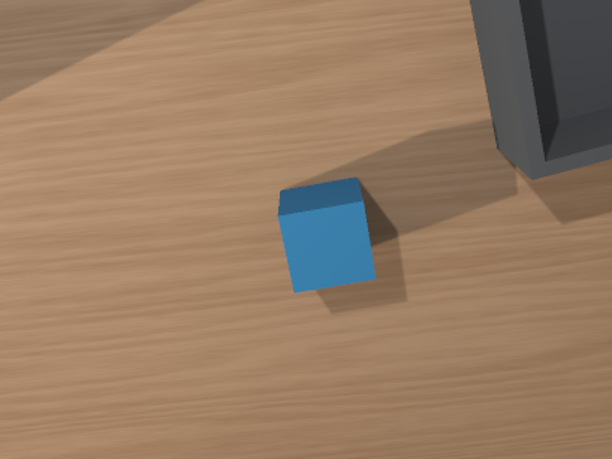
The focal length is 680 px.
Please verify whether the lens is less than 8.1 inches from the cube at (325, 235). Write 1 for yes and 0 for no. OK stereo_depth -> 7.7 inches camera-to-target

1

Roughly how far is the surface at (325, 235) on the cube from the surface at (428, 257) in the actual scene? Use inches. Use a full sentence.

The surface at (325, 235) on the cube and the surface at (428, 257) are 1.8 inches apart.

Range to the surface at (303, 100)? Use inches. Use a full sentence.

Seen from the camera, the surface at (303, 100) lies at a depth of 8.1 inches.

